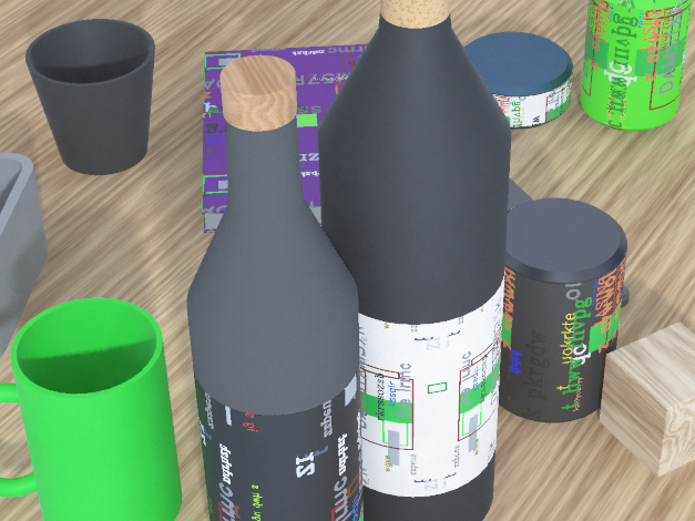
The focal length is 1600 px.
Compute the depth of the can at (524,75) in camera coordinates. 1133 millimeters
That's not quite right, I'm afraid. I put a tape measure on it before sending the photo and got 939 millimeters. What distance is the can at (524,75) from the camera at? 939 millimeters
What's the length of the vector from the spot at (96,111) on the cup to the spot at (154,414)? 269 millimeters
